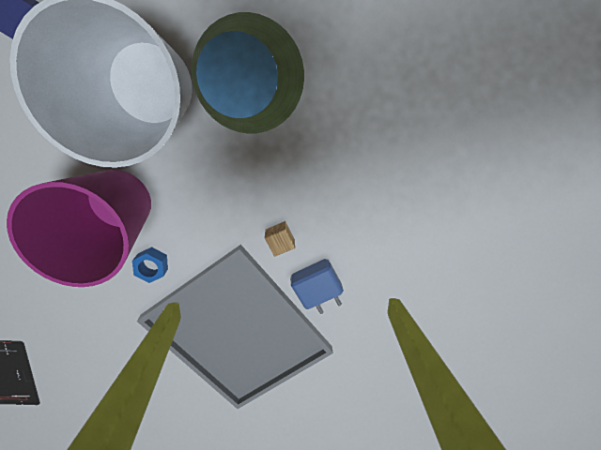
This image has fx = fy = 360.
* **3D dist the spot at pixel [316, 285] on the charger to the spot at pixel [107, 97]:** 218 mm
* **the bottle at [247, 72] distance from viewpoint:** 132 mm
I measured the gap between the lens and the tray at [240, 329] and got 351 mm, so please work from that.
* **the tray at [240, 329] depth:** 351 mm
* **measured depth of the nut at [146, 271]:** 319 mm
